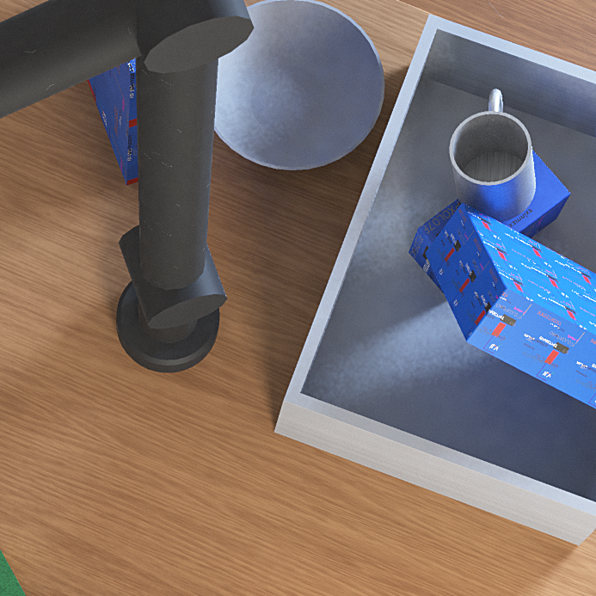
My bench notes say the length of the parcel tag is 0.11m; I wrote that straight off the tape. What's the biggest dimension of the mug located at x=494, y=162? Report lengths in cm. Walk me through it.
Distance from the camera ~ 219.4 cm
Endpoints: (483, 112), (503, 221)
Span in the image = sqrt((503 - 483)**2 + (221 - 112)**2) = 111 px
Focal length ~ 2400 px
True span = distance from the camera * span in the image / focal length = 219.4 * 111 / 2400 = 10.1 cm
